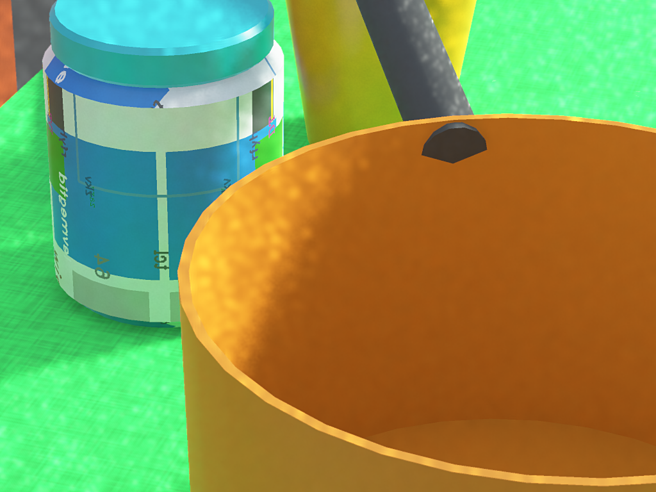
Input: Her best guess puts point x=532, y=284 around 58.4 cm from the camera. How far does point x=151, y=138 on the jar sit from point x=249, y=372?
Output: 11.5 cm
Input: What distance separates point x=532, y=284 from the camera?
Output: 64.9 cm
